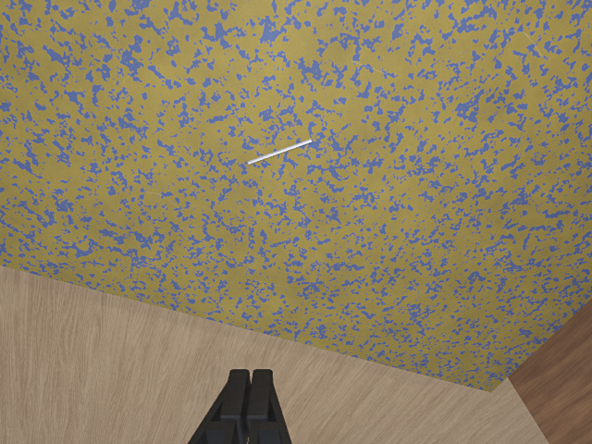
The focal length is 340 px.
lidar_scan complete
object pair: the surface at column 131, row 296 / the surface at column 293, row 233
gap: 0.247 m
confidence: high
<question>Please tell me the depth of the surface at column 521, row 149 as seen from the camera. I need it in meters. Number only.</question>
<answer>0.383</answer>
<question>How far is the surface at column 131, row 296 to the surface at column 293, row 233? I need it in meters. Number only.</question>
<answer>0.247</answer>
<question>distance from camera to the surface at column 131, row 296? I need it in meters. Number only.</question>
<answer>0.477</answer>
